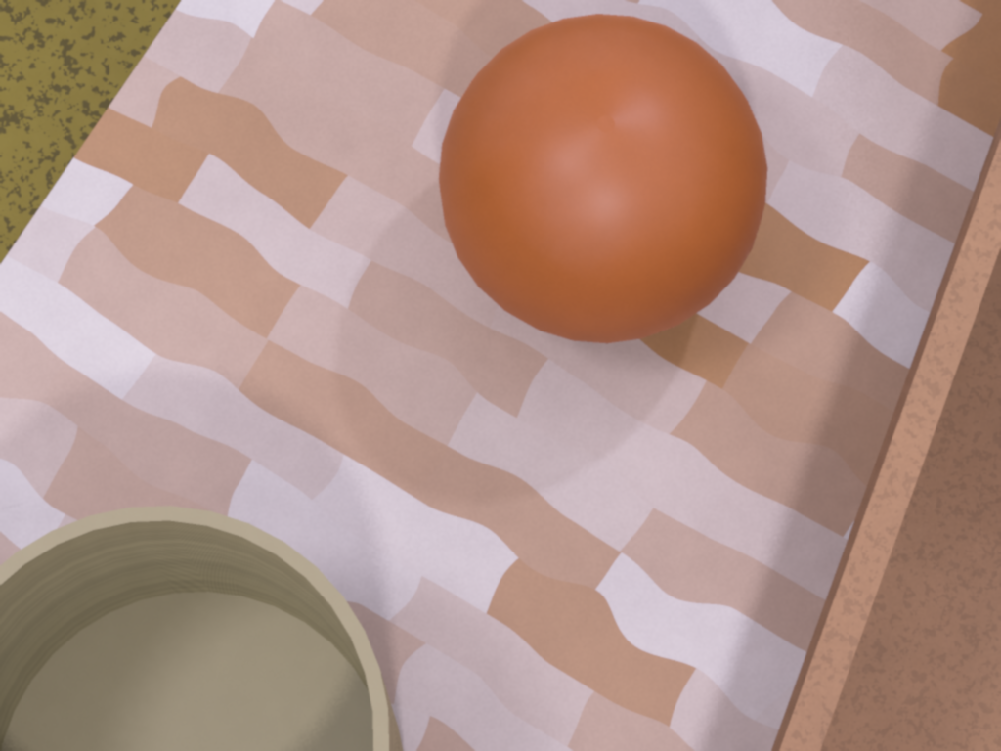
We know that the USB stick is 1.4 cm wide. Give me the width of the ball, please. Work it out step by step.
Depth ≈ 65.1 cm
Edges: (442, 201), (764, 155)
Size in the image = sqrt((764 - 442)^2 + (201 - 155)^2) = 325 px
Focal length ≈ 3060 px
Physical size = depth * size in the image / focal length = 65.1 * 325 / 3060 = 6.9 cm
